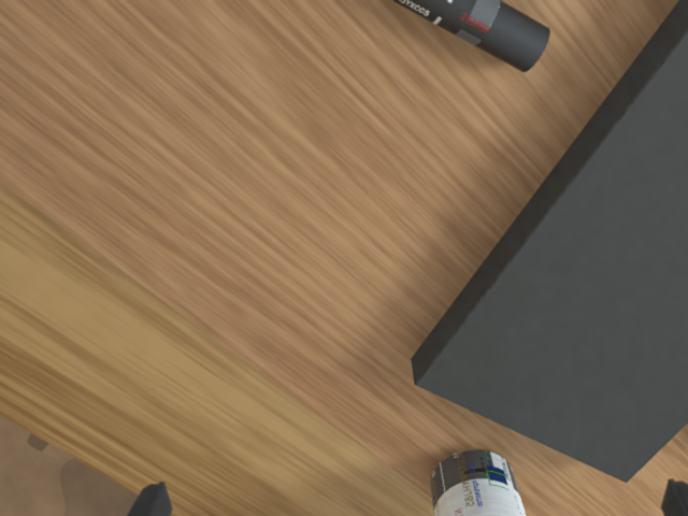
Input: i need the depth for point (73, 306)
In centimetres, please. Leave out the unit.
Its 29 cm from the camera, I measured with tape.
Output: 29
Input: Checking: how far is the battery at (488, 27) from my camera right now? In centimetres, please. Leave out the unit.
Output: 21.6
